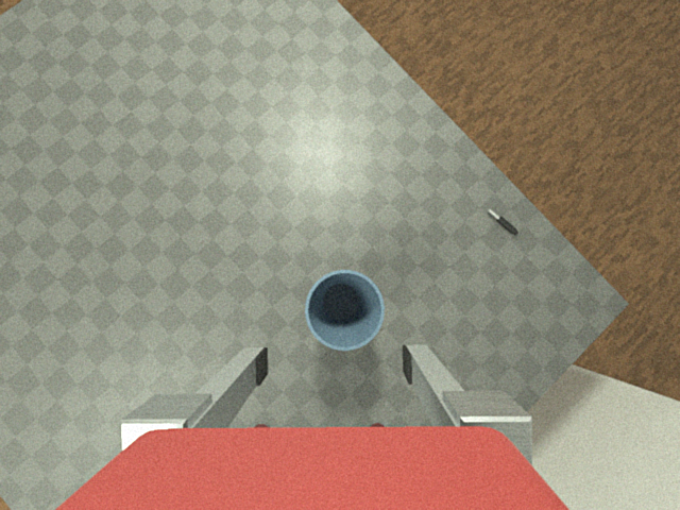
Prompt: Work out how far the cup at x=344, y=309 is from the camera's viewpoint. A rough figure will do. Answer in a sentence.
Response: The camera is separated from the cup at x=344, y=309 by 36 cm.

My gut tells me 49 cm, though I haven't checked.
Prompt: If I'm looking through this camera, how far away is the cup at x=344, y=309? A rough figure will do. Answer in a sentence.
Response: The distance between the lens and the cup at x=344, y=309 is 36 cm.

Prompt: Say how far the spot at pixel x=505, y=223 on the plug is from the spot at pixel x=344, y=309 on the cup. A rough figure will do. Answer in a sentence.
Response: Taking depth into account, the spot at pixel x=505, y=223 on the plug and the spot at pixel x=344, y=309 on the cup are 25 cm apart.

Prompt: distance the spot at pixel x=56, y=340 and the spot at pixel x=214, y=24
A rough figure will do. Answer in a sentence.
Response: The straight-line distance between the spot at pixel x=56, y=340 and the spot at pixel x=214, y=24 is 48 cm.

